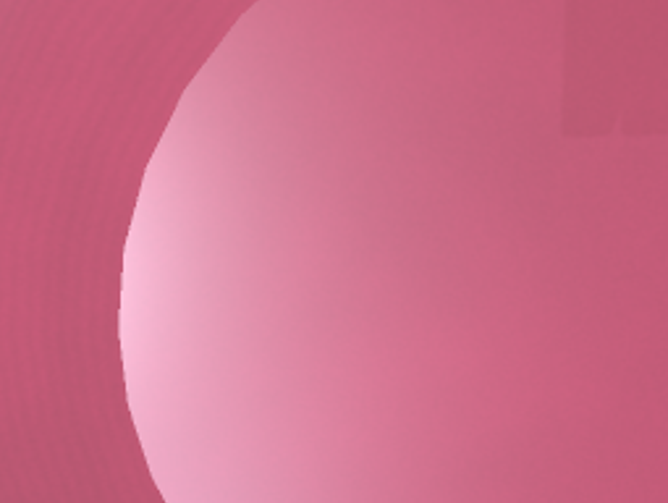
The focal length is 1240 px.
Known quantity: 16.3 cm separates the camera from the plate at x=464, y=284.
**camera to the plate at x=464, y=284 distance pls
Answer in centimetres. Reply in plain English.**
The distance from the camera to the plate at x=464, y=284 is 16.3 cm.

